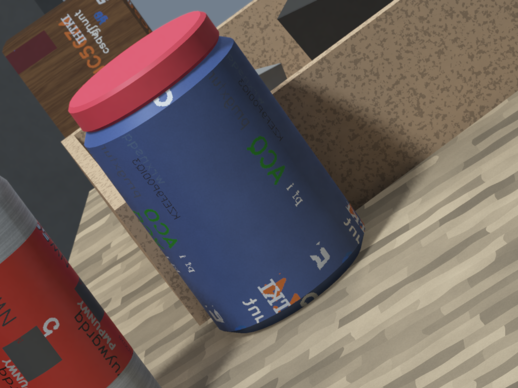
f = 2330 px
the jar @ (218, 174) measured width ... 87 mm
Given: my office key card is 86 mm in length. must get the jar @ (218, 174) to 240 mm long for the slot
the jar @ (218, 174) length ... 154 mm
